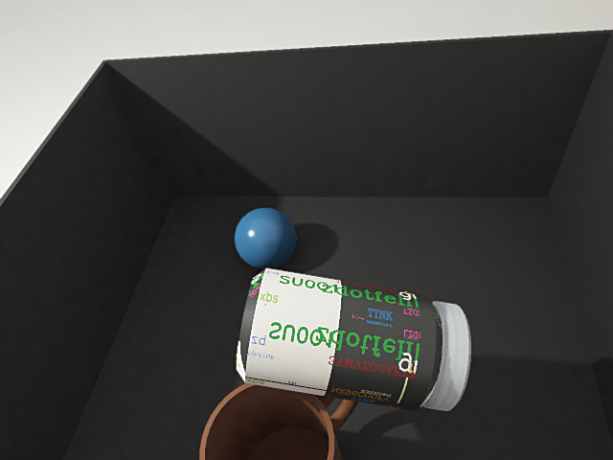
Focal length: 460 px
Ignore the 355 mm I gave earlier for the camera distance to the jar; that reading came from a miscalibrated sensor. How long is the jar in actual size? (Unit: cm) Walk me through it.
Distance from the camera ≈ 23.3 cm
Edges: (242, 323), (469, 361)
Span in the image = √((469 − 242)² + (361 − 323)²) = 230 px
Physical span = distance from the camera × span in the image / focal length = 23.3 × 230 / 460 = 11.7 cm
